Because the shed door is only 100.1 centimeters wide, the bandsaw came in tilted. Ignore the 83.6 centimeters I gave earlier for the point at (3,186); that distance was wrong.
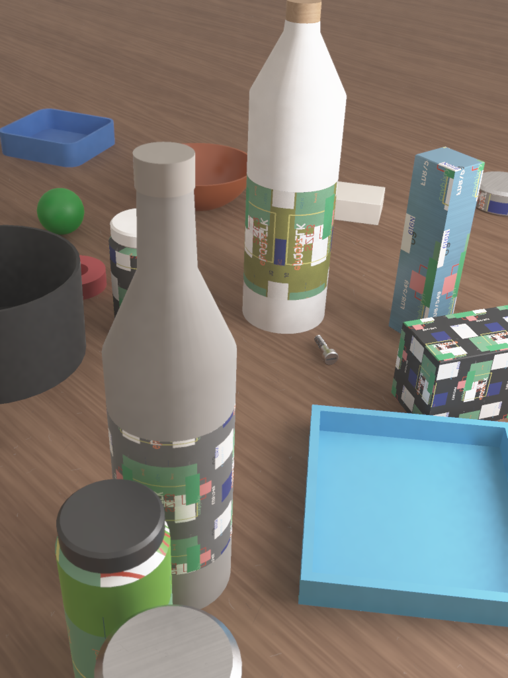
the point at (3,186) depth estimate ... 108.5 centimeters
